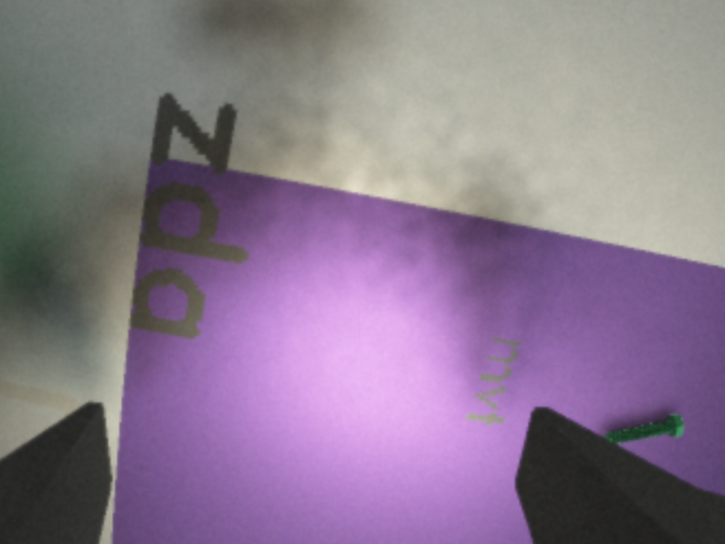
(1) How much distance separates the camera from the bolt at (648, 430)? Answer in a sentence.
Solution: Seen from the camera, the bolt at (648, 430) lies at a depth of 13.5 cm.
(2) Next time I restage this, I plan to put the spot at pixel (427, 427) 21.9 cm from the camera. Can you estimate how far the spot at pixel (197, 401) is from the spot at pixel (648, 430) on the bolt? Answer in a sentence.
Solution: From the spot at pixel (648, 430) on the bolt to the spot at pixel (197, 401) it is 9.5 cm.
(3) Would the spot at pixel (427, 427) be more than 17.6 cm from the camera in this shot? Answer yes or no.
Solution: no
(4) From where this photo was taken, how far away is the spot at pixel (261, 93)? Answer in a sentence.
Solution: The range from the camera to the spot at pixel (261, 93) is 10.4 cm.
